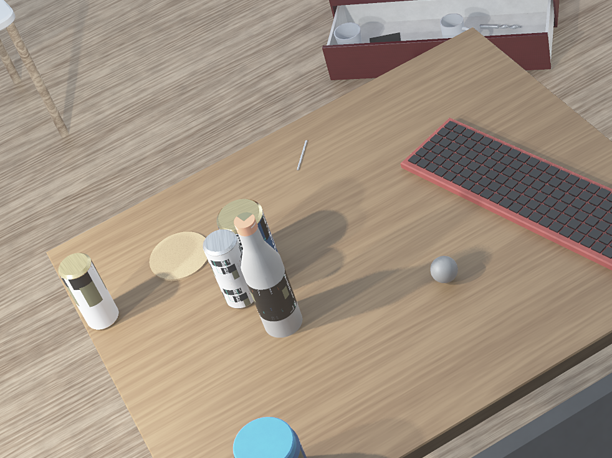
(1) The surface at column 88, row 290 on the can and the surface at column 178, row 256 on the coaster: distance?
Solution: about 0.19 m
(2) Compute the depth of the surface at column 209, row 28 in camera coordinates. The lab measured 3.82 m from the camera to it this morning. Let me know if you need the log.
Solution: 3.82 m
